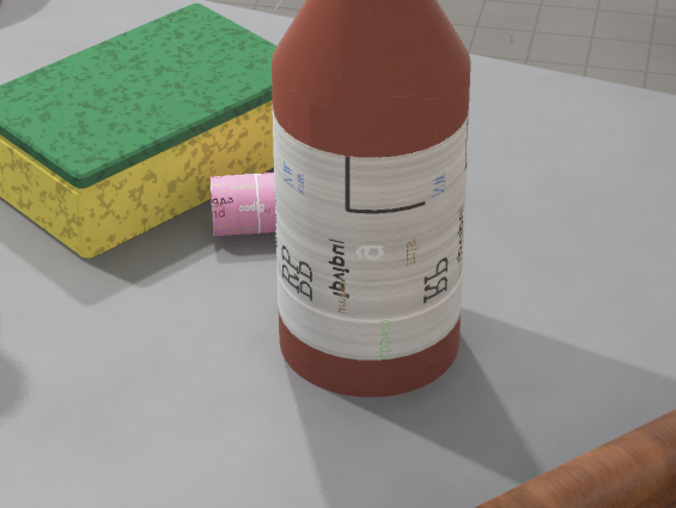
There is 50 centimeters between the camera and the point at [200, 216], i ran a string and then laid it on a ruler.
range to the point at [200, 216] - 50 centimeters
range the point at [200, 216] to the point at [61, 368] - 7.1 centimeters
